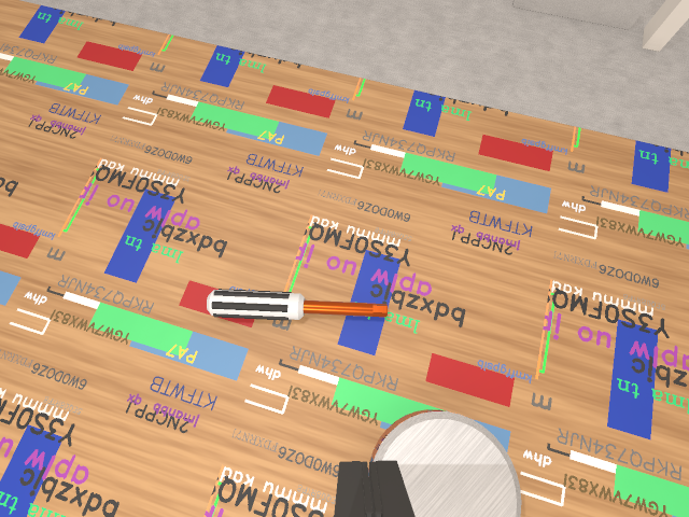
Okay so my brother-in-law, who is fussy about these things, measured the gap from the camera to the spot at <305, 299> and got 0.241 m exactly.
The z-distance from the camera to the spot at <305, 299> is 0.241 m.
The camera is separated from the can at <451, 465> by 0.192 m.
